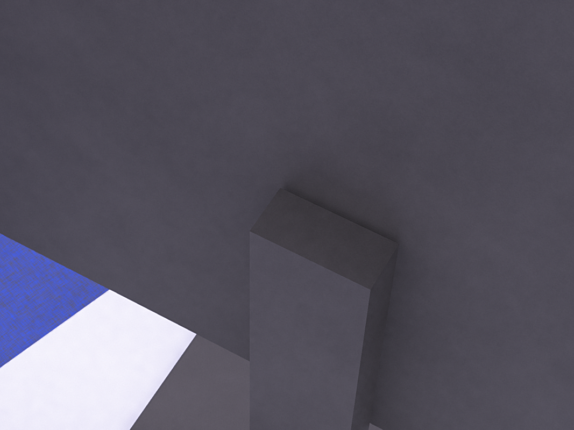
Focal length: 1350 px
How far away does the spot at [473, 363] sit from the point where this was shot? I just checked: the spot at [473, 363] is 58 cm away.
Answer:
58 cm.
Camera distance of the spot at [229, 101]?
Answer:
~53 cm.
